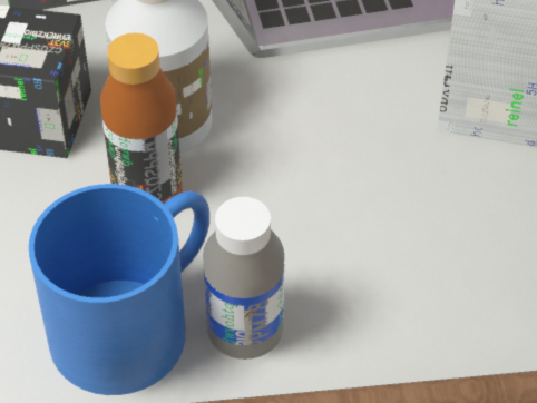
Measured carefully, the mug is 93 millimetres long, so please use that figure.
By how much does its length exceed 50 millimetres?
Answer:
43 millimetres
